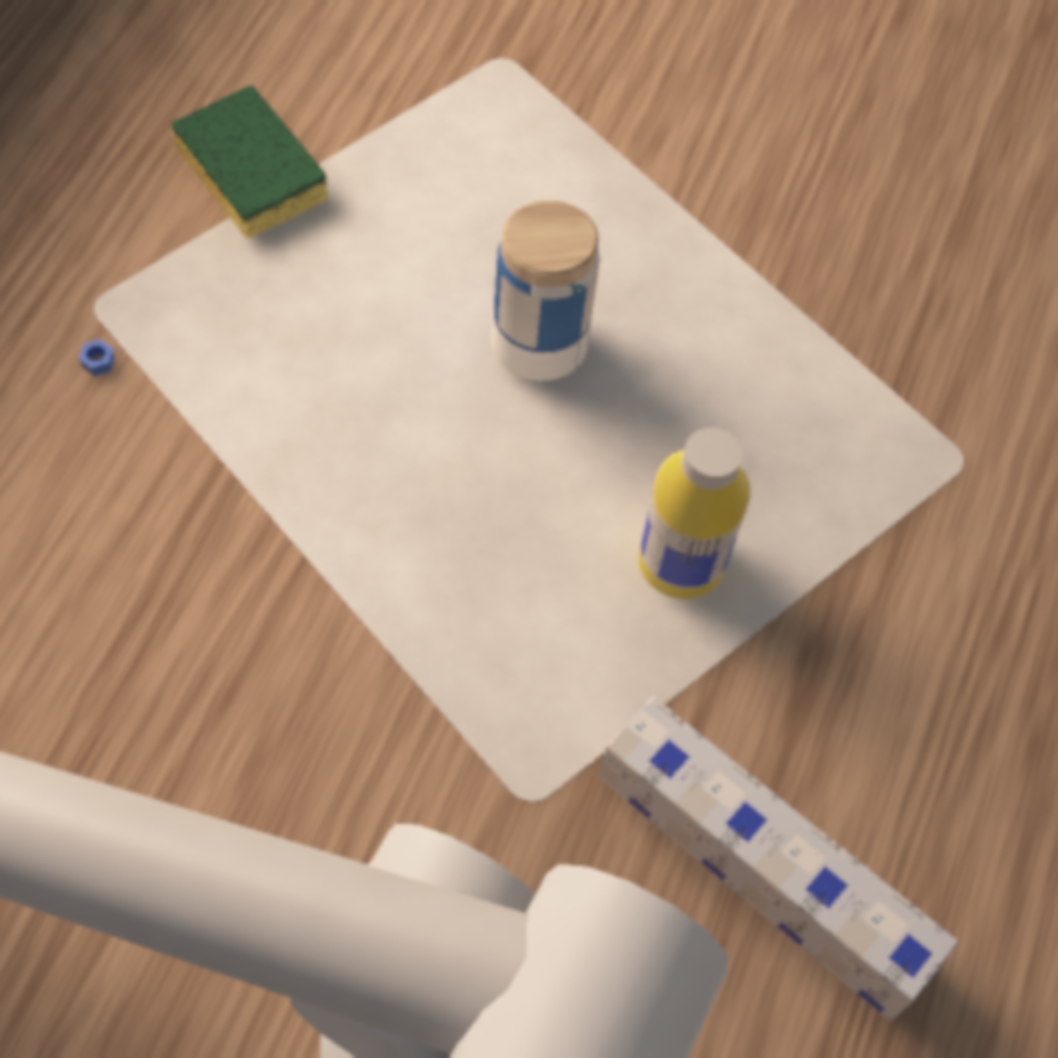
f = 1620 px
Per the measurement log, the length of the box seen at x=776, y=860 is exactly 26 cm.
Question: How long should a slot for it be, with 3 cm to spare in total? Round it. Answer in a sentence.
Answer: That would be 29 cm.

